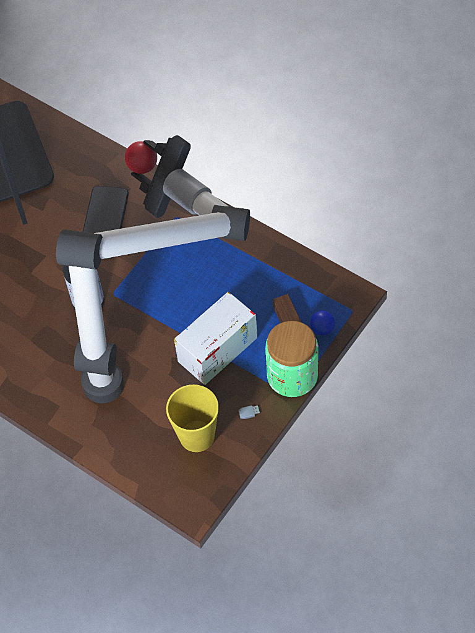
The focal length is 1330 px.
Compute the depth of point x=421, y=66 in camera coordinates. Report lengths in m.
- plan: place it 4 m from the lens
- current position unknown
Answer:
3.43 m
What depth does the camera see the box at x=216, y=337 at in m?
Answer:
2.22 m
